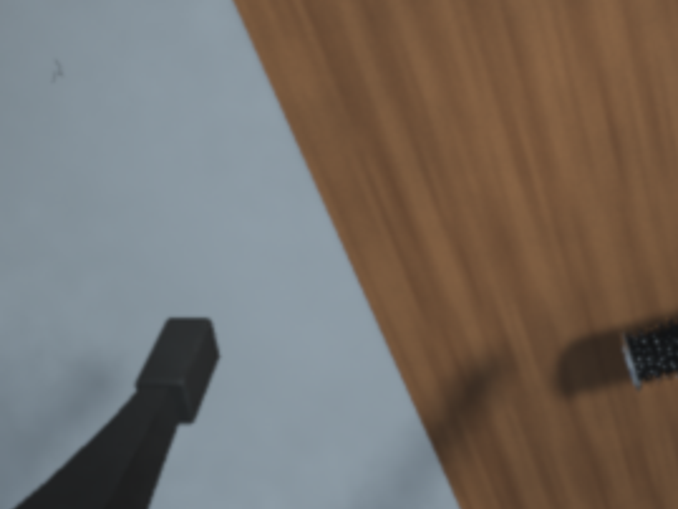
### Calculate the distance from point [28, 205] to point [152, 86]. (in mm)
46mm

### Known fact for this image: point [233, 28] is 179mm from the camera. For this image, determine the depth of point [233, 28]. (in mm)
179mm

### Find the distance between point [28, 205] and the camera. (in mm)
210mm

